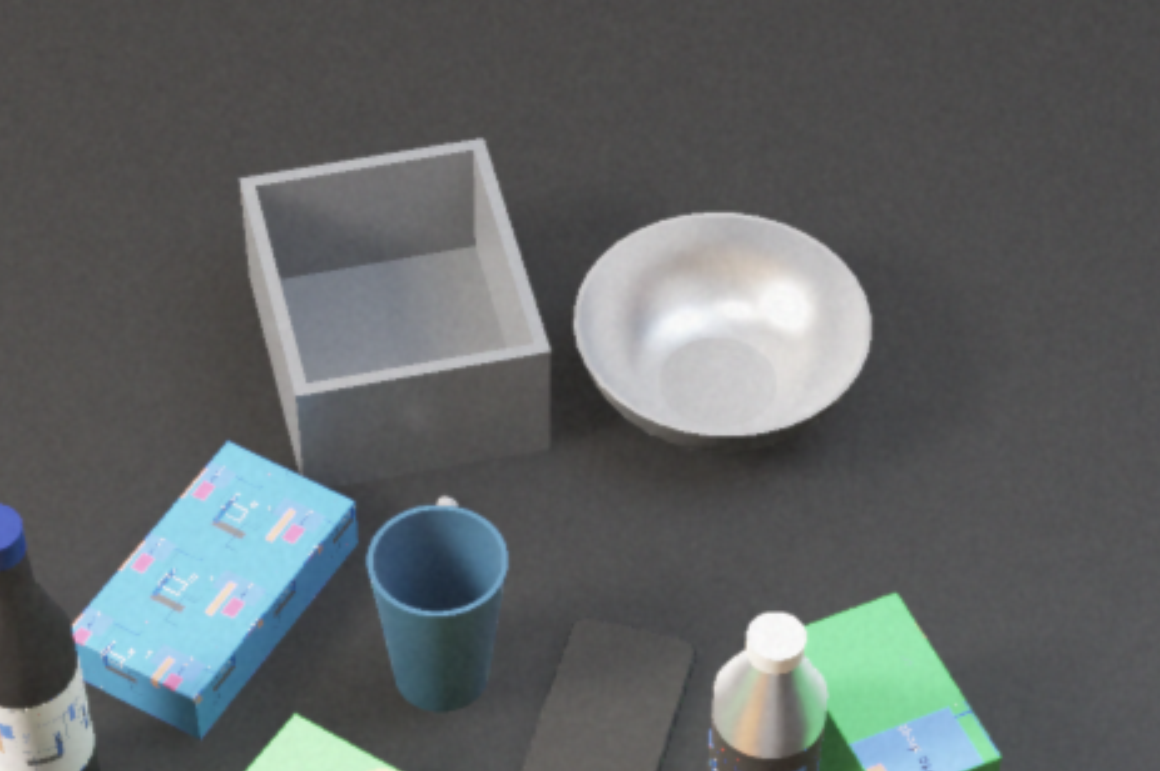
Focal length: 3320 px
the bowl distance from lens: 6.7 feet.
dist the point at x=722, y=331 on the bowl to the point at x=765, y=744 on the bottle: 1.3 feet.
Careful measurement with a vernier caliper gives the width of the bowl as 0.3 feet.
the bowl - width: 0.3 feet.
